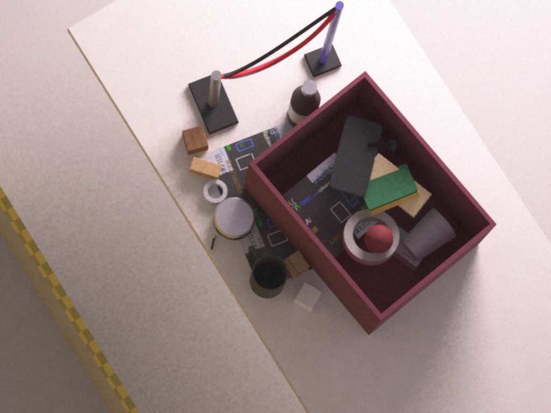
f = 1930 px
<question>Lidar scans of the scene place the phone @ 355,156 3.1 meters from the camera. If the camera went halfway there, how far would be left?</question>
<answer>1.55 meters</answer>
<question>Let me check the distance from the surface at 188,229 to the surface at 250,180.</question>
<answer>~0.61 meters</answer>
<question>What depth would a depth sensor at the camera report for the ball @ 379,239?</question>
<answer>~3.05 meters</answer>
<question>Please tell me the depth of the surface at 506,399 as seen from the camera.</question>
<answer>~3.17 meters</answer>
